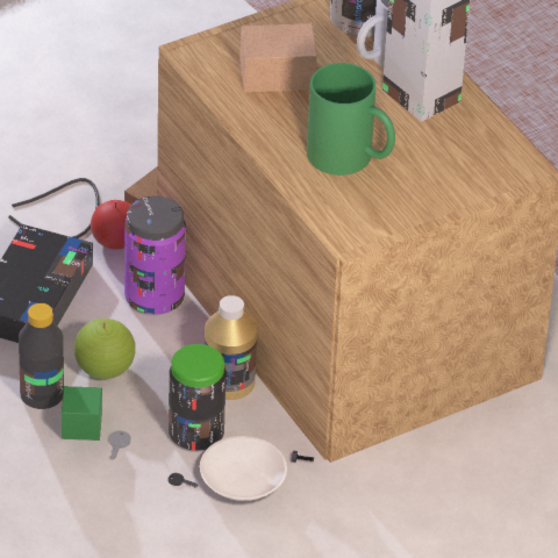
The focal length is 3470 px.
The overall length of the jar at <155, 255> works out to 0.5 ft.
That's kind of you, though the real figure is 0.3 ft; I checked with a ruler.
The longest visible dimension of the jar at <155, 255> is 0.3 ft.
